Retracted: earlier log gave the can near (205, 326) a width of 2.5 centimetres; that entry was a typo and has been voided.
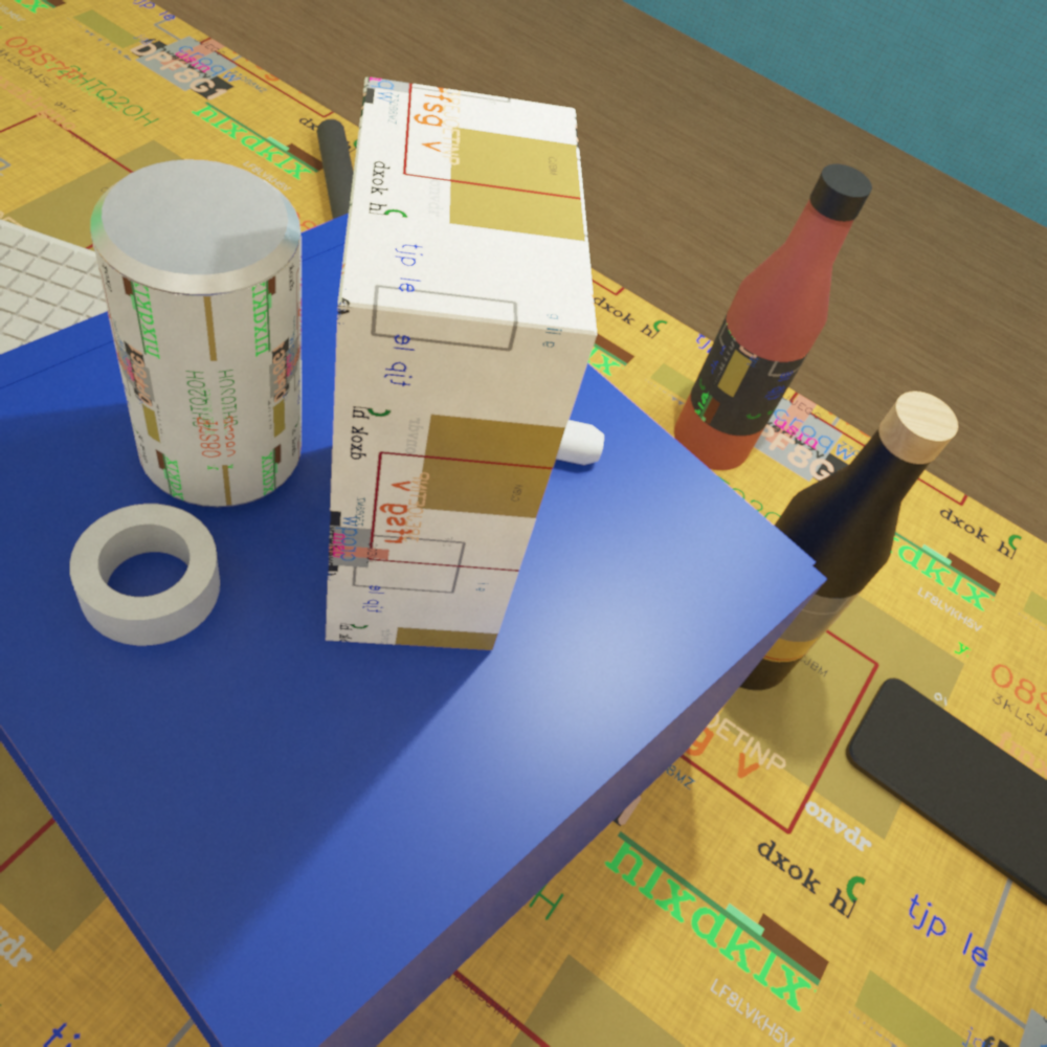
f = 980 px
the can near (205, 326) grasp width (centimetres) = 6.5
